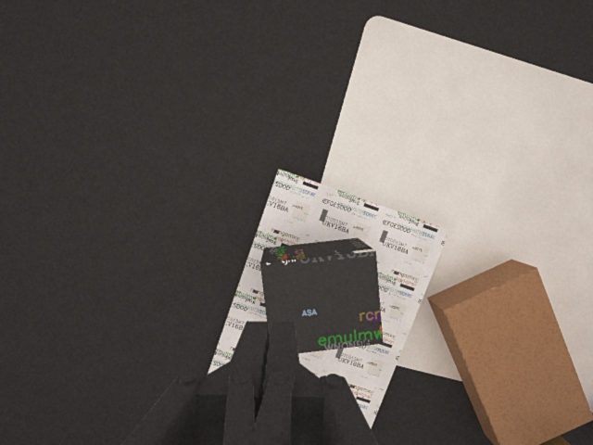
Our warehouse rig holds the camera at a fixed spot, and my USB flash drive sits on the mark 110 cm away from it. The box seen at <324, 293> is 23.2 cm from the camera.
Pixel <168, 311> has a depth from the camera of 30.3 cm.
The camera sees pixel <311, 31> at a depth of 28.3 cm.
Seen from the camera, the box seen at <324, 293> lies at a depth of 23.2 cm.
